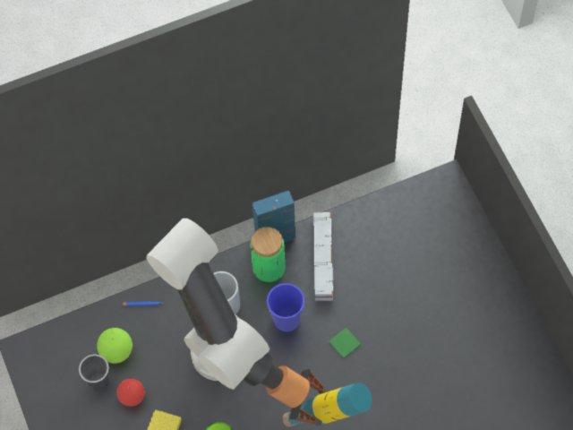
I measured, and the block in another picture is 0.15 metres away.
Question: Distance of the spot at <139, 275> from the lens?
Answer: 4.1 metres.

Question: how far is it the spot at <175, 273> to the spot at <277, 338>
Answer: 0.55 metres.

